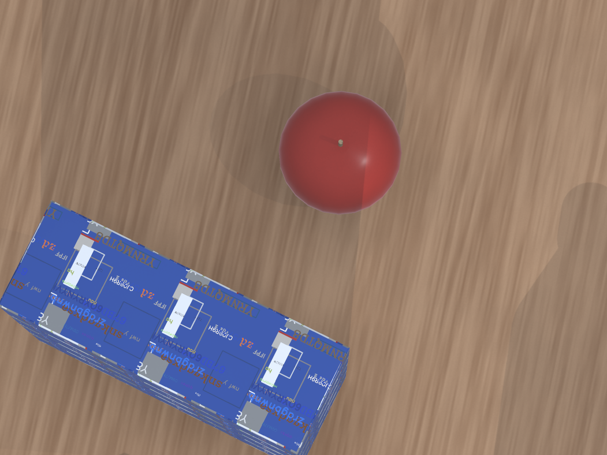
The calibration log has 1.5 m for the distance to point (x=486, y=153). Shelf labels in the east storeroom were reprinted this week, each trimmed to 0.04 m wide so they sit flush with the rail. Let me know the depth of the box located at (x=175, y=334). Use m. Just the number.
1.29
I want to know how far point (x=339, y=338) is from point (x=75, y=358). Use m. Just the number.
0.13
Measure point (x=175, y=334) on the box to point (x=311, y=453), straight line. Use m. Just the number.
0.21
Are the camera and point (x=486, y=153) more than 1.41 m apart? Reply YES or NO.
YES
